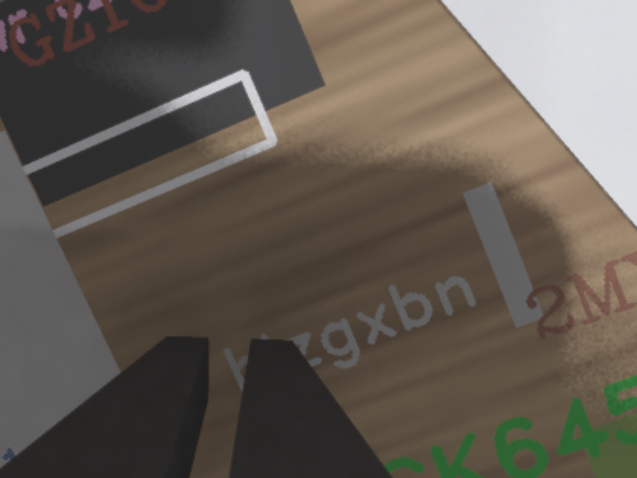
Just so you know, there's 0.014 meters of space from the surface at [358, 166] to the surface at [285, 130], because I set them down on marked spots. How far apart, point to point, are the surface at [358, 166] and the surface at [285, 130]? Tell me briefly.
Straight line: 0.014 meters.
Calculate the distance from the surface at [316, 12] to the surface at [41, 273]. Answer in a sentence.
I get 0.068 meters.
